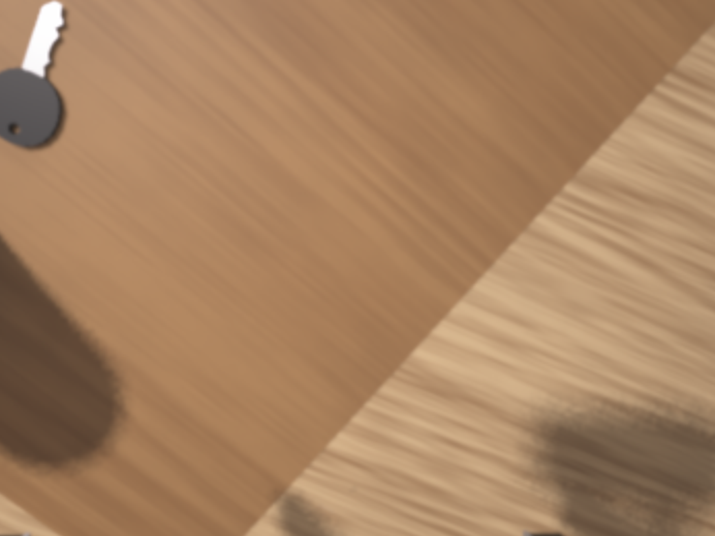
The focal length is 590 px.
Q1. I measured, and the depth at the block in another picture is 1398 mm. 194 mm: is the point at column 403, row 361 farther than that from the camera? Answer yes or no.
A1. Yes.

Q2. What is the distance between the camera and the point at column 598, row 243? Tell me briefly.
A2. I'd estimate 230 mm.

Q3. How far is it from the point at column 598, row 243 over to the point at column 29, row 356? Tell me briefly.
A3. Close to 219 mm.

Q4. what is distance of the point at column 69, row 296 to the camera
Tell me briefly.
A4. Looks like 211 mm.

